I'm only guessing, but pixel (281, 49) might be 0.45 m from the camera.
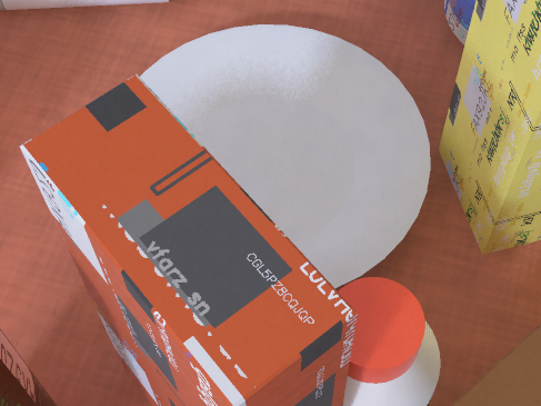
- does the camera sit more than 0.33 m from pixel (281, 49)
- yes
